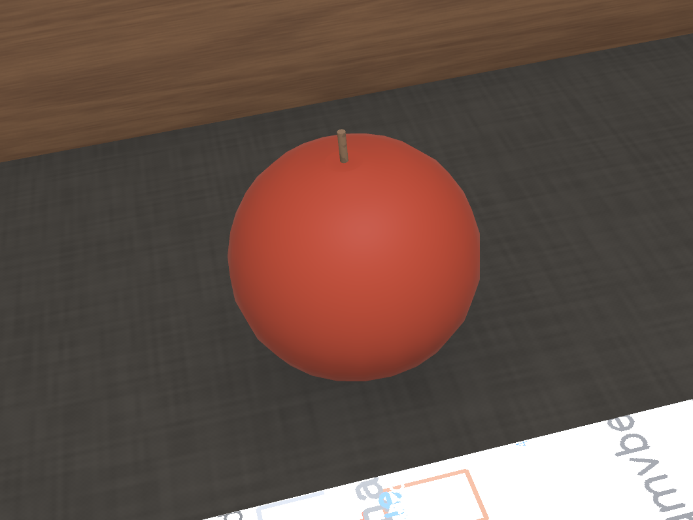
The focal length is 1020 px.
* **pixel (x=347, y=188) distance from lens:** 29.5 centimetres
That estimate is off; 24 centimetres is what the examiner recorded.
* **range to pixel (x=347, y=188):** 24 centimetres
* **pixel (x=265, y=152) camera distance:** 36.4 centimetres
